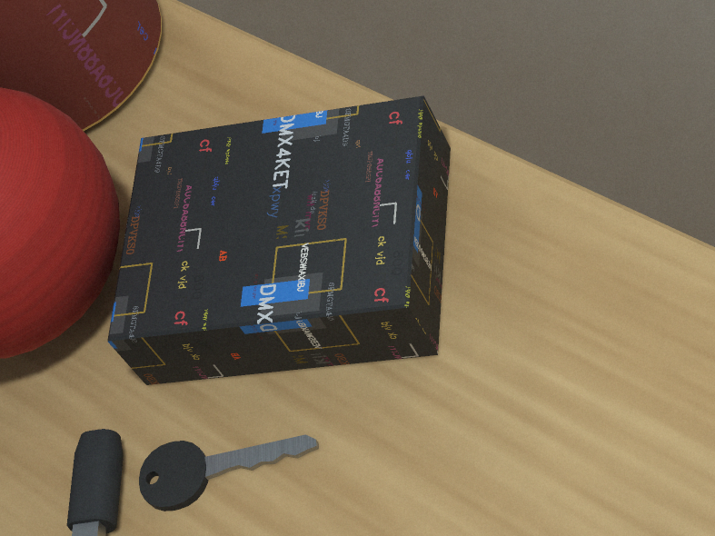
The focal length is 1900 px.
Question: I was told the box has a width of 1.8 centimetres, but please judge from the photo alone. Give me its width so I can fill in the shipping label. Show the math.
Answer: Distance ≈ 54.8 cm
Endpoints: (120, 257), (445, 223)
Apparent span = √((445 - 120)² + (257 - 223)²) = 327 px
Real span = distance · apparent span / focal length = 54.8 · 327 / 1900 = 9.4 cm
